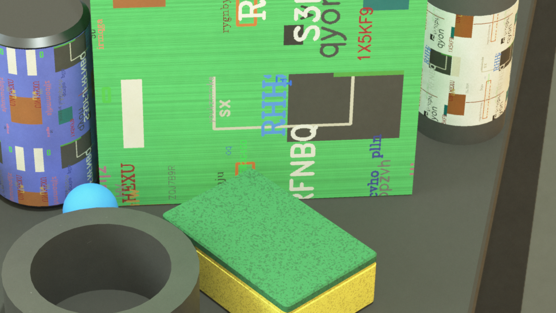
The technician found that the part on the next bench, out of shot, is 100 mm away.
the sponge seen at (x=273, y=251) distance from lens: 973 mm
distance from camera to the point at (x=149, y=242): 968 mm
